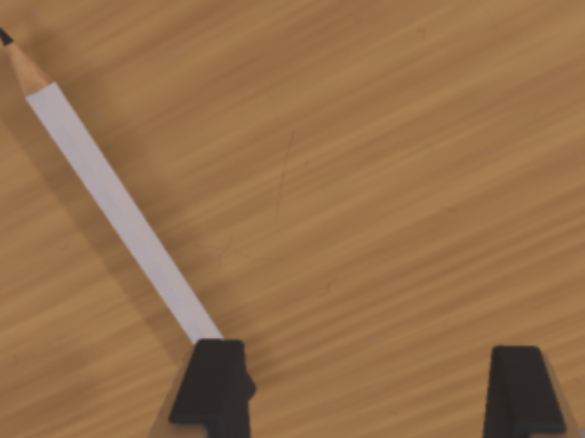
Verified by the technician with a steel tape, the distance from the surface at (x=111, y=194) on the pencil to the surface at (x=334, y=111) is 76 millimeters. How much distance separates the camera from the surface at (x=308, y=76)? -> 220 millimeters
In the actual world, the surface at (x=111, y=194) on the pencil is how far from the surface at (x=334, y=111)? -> 76 millimeters
